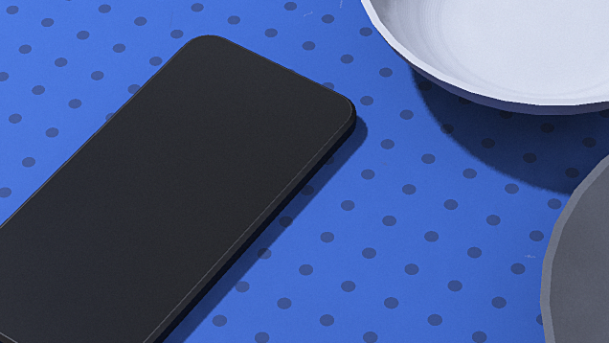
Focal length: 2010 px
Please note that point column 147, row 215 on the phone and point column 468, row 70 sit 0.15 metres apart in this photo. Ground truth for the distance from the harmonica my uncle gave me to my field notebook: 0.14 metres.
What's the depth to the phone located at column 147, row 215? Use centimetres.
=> 77.4
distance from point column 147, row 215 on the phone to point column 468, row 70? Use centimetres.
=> 15
